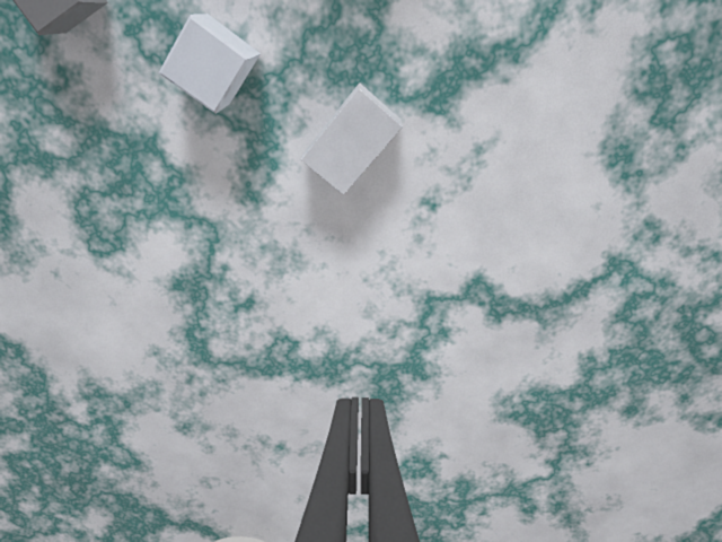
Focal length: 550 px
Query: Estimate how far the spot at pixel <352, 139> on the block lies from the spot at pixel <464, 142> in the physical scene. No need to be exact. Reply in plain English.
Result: Straight line: 7cm.
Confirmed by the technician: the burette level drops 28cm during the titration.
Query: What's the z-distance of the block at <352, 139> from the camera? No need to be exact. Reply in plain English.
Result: Around 31cm.
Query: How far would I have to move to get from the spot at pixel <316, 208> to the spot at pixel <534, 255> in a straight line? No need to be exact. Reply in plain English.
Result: Close to 15cm.
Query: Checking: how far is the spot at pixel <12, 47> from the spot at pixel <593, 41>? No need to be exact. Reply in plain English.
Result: Estimated: 33cm.
